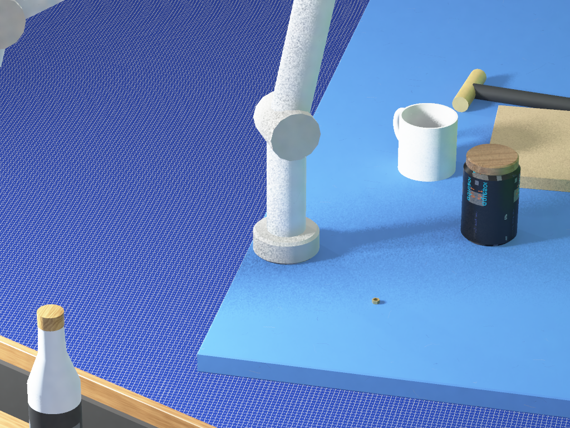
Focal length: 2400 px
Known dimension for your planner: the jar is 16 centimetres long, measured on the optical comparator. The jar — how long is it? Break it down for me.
Actual span: about 16.0 cm (from the question)
No estimate is needed, so the answer is 16.0 cm.
